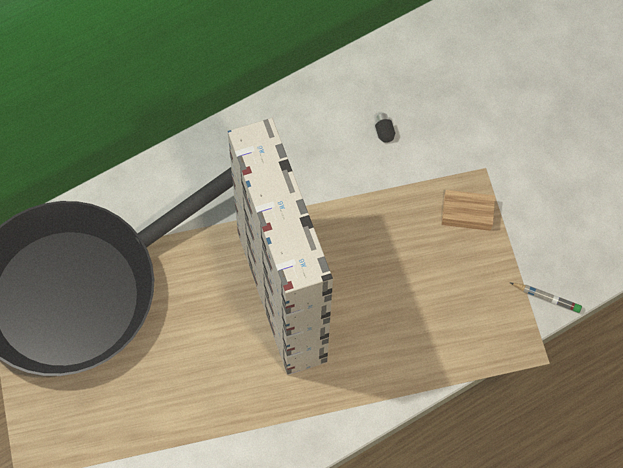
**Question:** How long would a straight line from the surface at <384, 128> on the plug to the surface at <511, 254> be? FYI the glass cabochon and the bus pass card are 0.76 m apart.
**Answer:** 0.24 m

